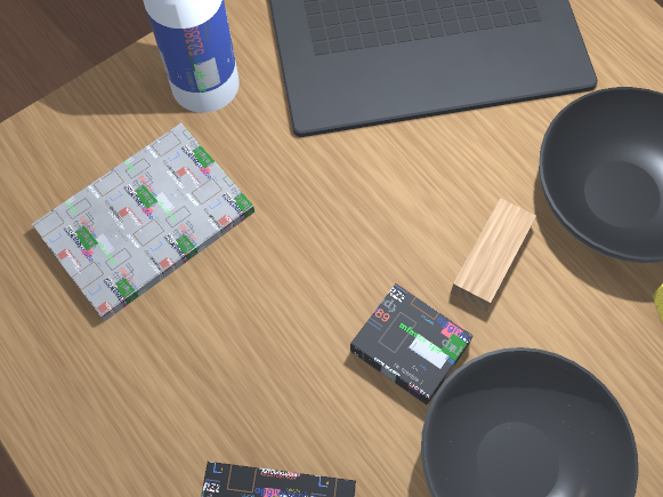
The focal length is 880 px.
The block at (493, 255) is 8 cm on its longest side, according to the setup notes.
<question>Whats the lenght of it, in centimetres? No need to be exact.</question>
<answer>It's 8 cm long.</answer>
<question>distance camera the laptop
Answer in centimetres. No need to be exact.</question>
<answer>It's 72 cm away.</answer>
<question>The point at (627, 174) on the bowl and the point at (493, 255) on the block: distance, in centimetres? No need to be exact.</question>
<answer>It comes to 13 cm.</answer>
